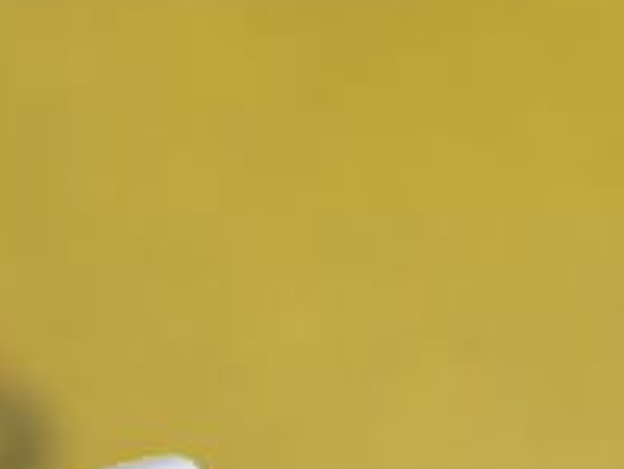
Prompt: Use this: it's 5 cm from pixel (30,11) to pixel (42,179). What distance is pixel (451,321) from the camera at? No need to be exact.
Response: 37 cm

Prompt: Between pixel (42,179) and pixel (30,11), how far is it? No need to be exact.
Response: 5 cm

